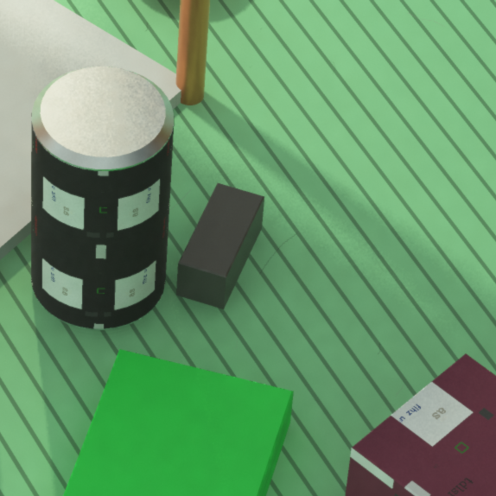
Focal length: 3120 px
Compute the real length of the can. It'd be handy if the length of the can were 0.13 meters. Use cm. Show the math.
Depth ~ 148.3 cm
Edges: (102, 66), (102, 329)
Apparent span = 329 - 66 = 263 px
Physical span = depth * apparent span / focal length = 148.3 * 263 / 3120 = 12.5 cm
